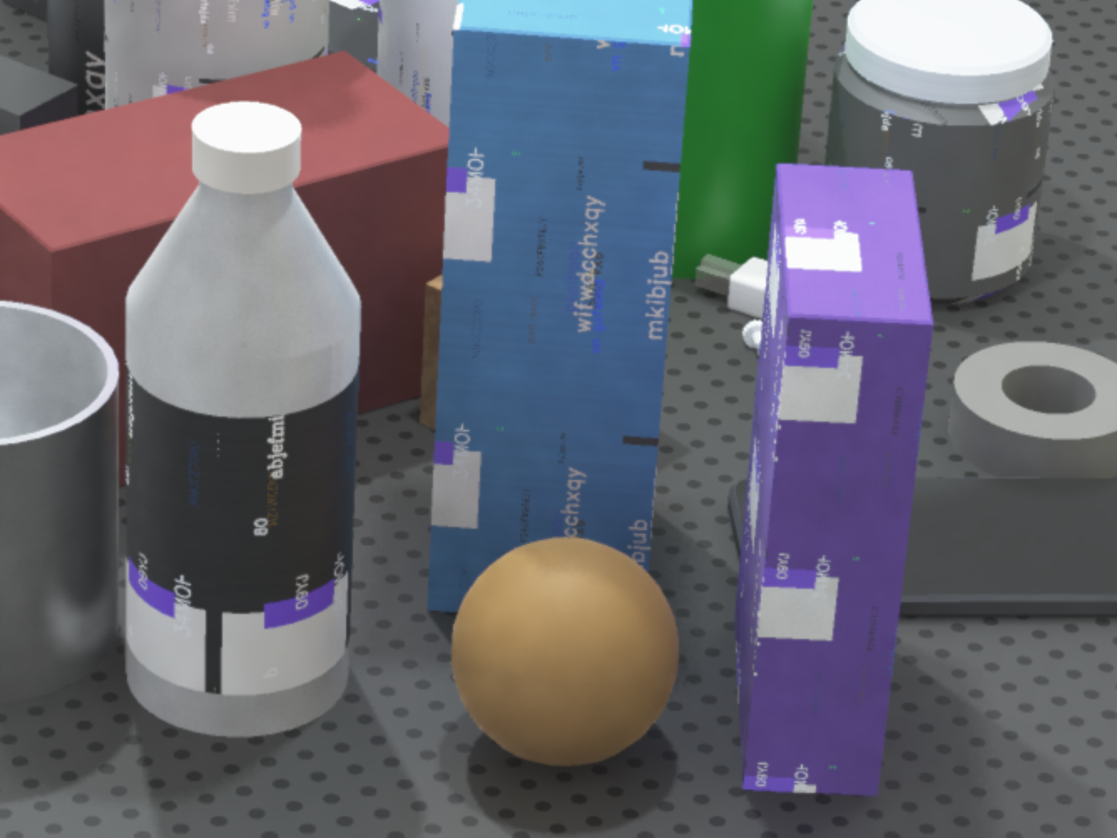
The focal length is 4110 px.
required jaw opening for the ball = 6.5 cm
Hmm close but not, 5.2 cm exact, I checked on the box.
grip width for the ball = 5.2 cm
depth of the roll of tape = 111.7 cm
